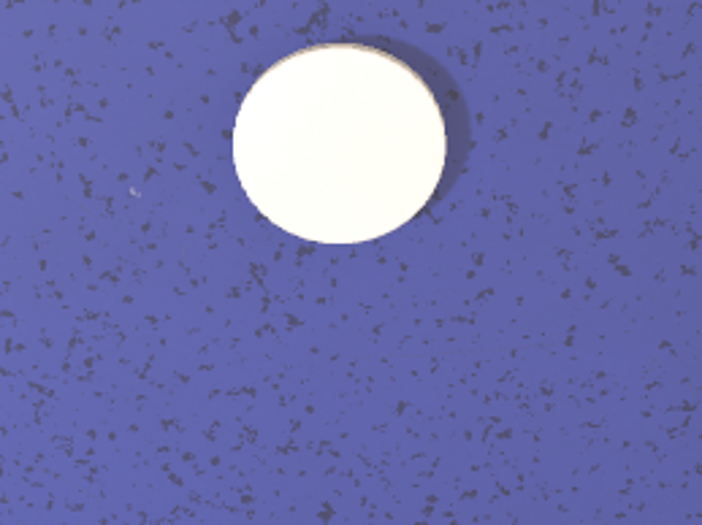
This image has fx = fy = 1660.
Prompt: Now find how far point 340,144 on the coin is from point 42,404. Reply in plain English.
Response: About 5.5 centimetres apart.

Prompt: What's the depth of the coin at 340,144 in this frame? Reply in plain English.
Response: It's 20 centimetres away.

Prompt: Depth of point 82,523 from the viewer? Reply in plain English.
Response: Close to 22.8 centimetres.

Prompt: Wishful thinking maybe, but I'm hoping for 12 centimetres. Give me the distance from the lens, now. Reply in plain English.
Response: It's 22.8 centimetres away.

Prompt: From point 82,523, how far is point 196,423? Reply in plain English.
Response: My estimate is 2.4 centimetres.

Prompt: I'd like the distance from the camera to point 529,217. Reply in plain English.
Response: It's about 20.7 centimetres away.

